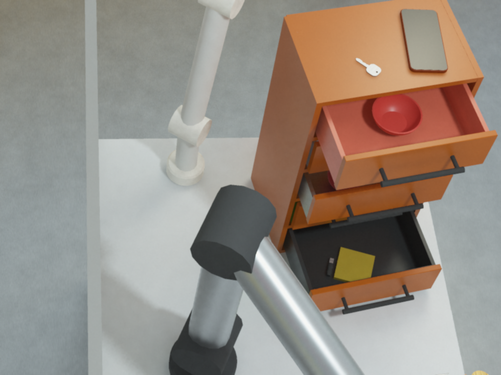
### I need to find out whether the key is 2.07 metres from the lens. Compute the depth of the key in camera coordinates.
around 1.84 metres

